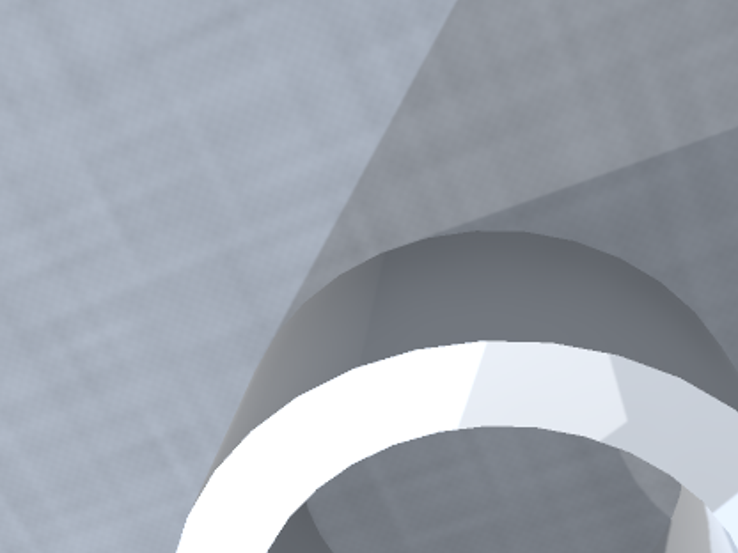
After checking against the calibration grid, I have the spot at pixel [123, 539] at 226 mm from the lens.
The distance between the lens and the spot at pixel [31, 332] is 208 mm.
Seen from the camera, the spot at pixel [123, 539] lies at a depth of 226 mm.
